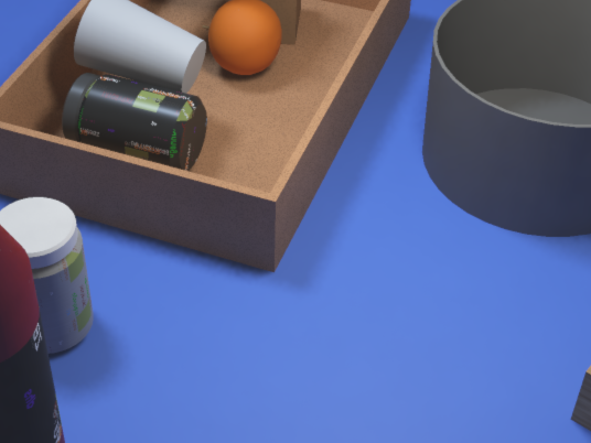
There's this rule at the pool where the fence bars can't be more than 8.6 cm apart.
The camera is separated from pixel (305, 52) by 108 cm.
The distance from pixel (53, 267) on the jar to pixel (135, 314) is 10.5 cm.
